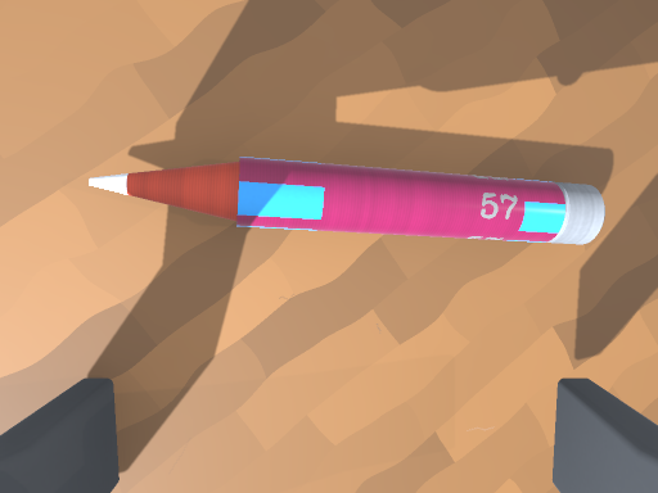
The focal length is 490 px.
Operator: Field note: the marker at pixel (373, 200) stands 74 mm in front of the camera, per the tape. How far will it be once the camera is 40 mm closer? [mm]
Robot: 34
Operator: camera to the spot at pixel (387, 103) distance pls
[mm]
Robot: 84
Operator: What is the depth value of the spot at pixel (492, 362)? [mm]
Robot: 93
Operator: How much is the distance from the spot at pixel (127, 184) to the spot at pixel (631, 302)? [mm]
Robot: 95
